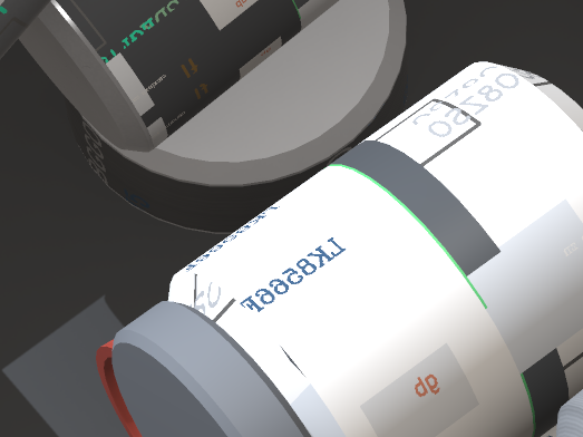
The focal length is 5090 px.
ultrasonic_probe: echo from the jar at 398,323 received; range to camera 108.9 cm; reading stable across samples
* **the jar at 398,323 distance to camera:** 108.9 cm
